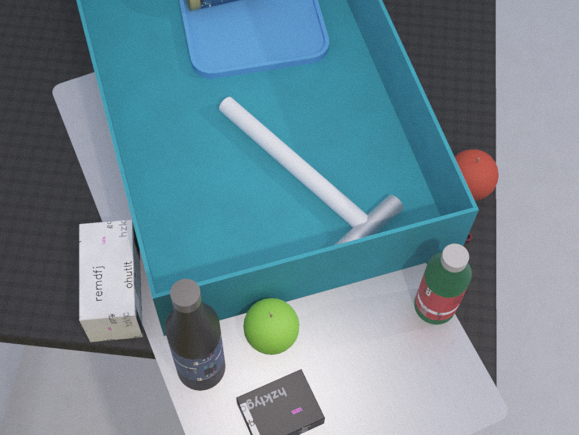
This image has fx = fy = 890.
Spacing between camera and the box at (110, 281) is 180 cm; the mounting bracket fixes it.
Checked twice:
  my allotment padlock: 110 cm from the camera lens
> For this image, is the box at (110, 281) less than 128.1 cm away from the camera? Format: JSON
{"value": false}
